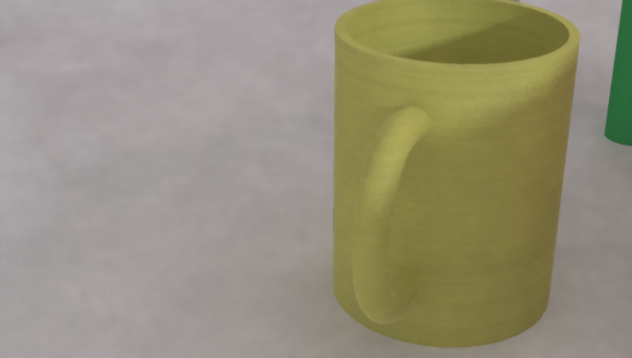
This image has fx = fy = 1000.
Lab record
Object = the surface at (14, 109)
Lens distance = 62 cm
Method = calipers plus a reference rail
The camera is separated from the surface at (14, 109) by 62 cm.
